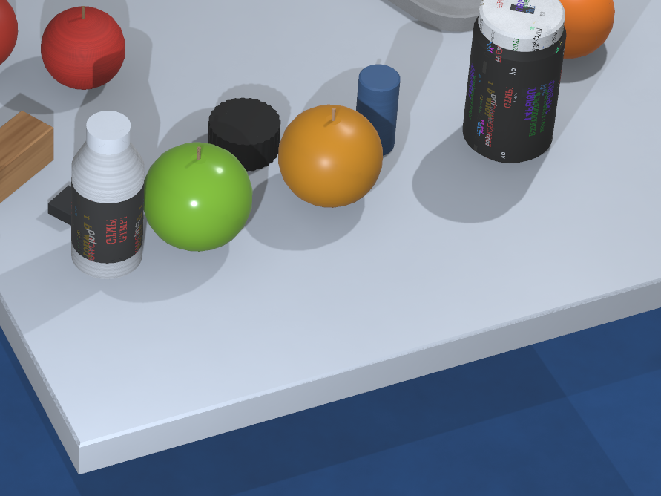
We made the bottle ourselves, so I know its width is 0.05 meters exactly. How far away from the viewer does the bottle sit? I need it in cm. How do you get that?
Real span ≈ 5.0 cm, as given
Edges: (71, 194), (143, 194)
Span in pixels = 143 - 71 = 72 px
Focal length ≈ 3330 px
Distance = focal length × real span / span in pixels = 3330 × 5.0 / 72 = 231.2 cm
